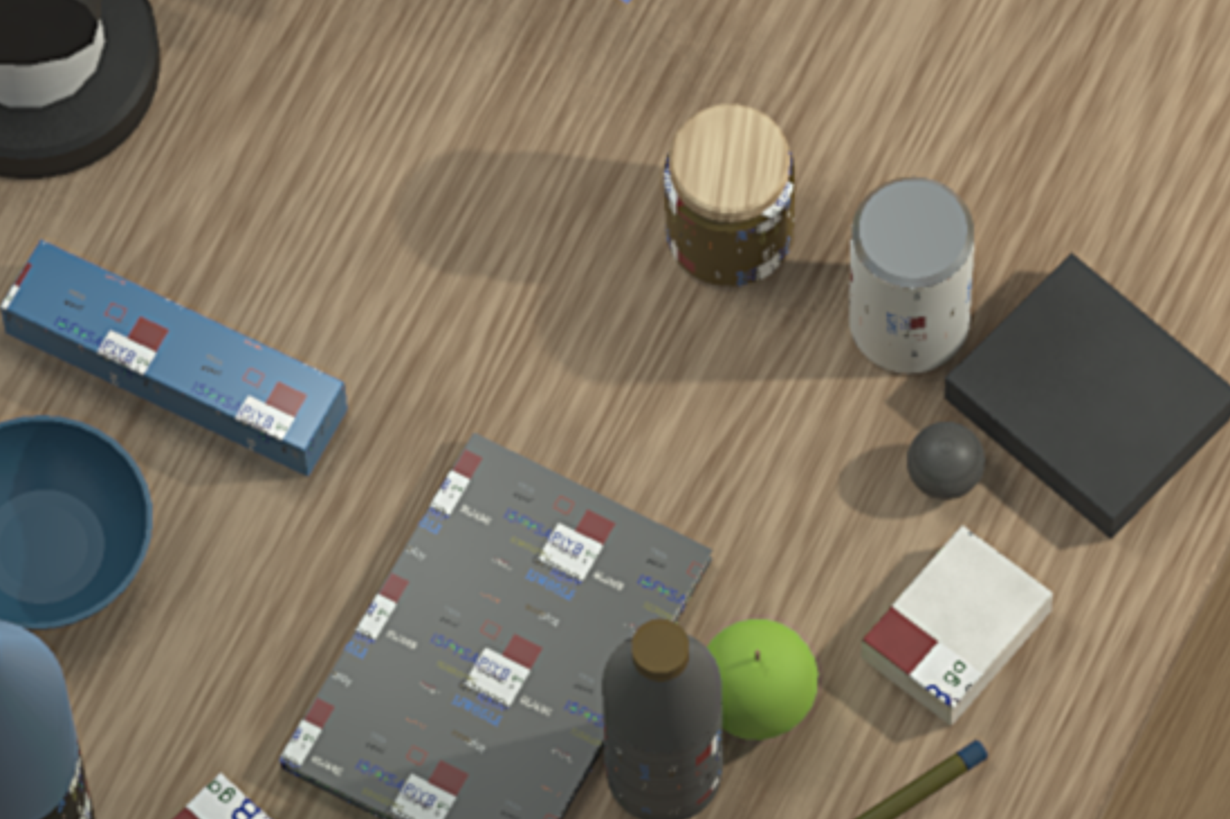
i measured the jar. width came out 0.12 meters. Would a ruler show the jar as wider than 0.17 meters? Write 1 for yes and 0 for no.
0
